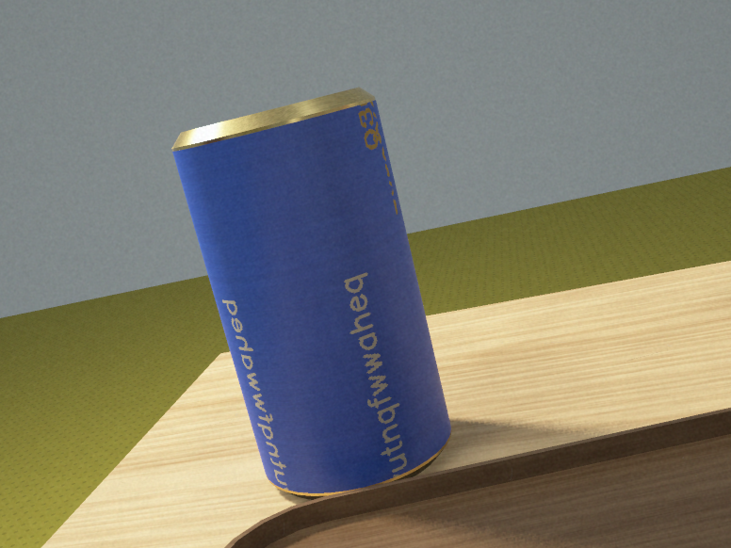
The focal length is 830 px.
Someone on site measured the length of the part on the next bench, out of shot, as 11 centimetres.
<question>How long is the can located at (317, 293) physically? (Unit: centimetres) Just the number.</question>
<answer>11.7</answer>
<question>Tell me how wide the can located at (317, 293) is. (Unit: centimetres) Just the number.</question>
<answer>6.2</answer>
